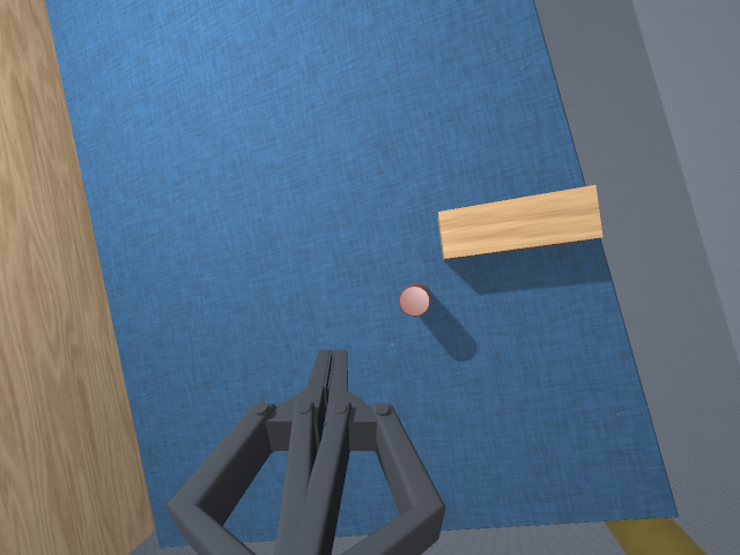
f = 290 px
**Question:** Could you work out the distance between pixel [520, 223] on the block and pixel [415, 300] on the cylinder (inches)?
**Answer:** 5 in

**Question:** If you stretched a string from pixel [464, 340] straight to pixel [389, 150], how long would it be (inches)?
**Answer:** 9 in

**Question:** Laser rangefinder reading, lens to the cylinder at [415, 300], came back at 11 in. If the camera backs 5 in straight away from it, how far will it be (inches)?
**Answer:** 16 in

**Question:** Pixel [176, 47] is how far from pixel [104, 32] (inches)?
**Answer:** 5 in

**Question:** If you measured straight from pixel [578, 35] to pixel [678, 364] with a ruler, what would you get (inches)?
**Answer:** 49 in

